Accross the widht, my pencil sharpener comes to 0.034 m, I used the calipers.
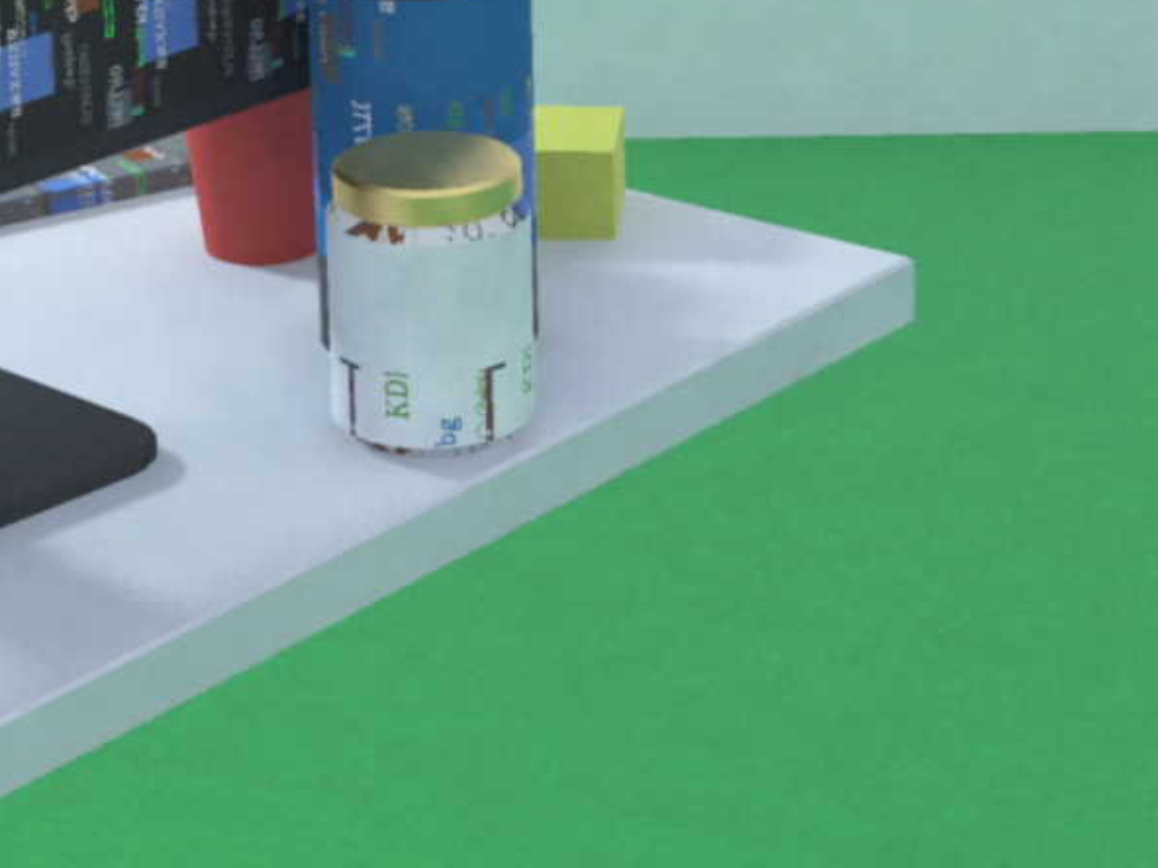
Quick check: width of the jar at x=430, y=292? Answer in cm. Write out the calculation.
Depth: about 206.8 cm
Edge pixels: (330, 296), (531, 290)
Span in the image = sqrt((531 - 330)^2 + (296 - 290)^2) = 201 px
Focal length: about 5460 px
Real span = depth * span in the image / focal length = 206.8 * 201 / 5460 = 7.6 cm
